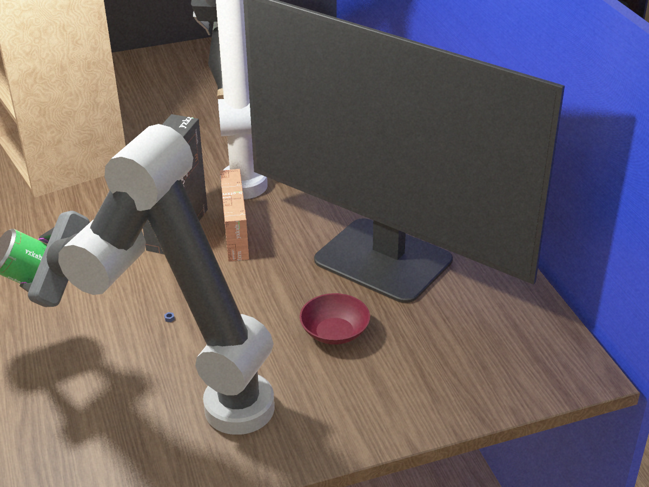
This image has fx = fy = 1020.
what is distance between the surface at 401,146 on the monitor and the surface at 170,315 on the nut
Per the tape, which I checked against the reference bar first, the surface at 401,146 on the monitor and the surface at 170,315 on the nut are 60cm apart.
60cm
